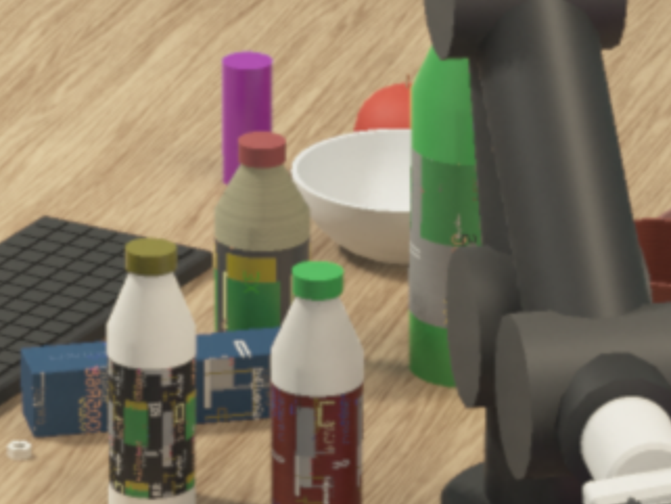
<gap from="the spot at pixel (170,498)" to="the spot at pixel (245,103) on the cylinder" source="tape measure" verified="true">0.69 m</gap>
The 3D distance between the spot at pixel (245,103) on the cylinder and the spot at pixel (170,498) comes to 0.69 m.
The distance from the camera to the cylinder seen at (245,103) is 5.42 m.
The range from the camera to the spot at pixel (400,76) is 5.71 m.
